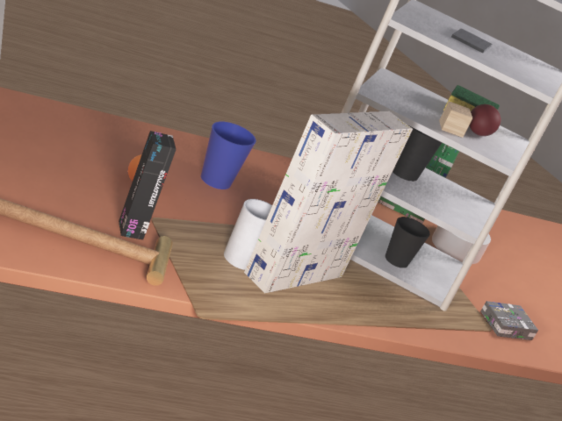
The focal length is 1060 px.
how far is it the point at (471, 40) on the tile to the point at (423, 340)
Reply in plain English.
A string stretched from the point at (471, 40) on the tile to the point at (423, 340) would measure 0.52m.
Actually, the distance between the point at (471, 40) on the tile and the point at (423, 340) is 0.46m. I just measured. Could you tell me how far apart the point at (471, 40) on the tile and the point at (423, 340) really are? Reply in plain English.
The straight-line distance between the point at (471, 40) on the tile and the point at (423, 340) is 0.46m.
